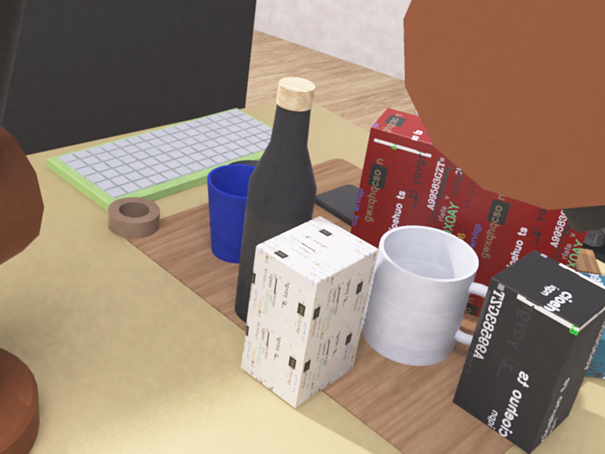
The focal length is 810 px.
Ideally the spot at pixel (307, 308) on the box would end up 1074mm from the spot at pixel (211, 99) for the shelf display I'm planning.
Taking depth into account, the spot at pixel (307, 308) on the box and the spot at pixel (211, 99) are 778mm apart.
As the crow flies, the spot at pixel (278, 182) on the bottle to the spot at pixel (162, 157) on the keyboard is 342mm.
